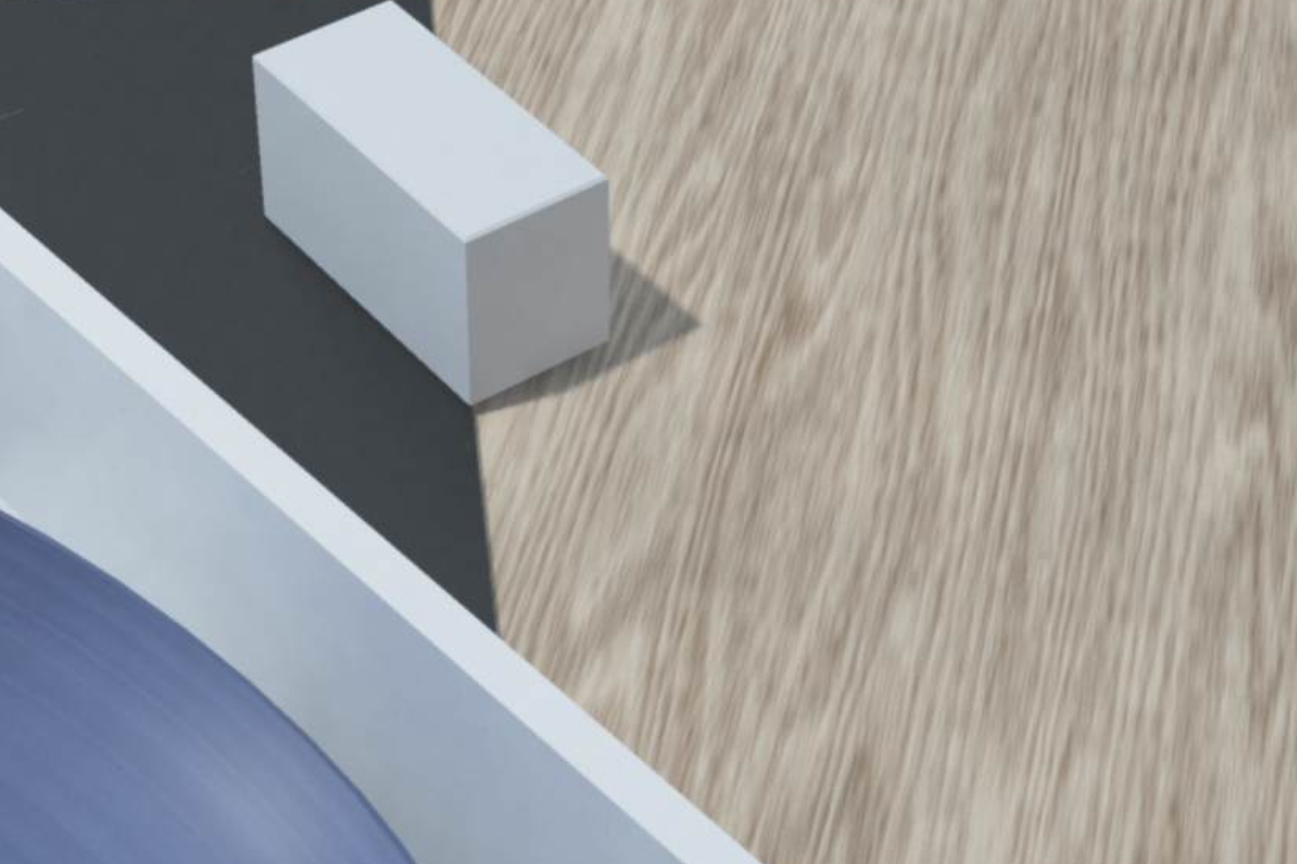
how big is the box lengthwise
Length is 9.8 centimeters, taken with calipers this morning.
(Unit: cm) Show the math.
Physical size = 9.8 cm (your figure)
Answer: 9.8 cm
